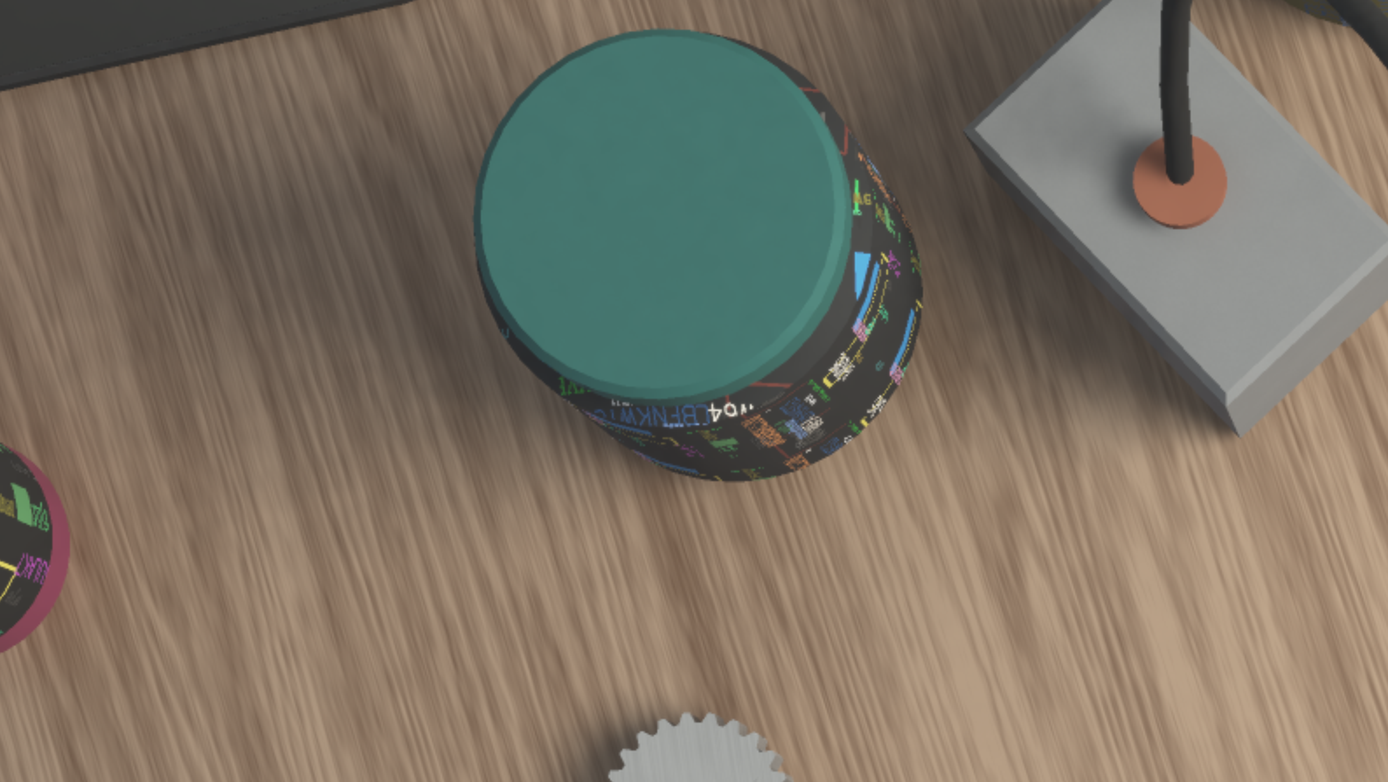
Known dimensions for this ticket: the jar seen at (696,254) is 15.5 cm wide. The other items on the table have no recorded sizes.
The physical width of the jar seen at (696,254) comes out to 15.5 cm.
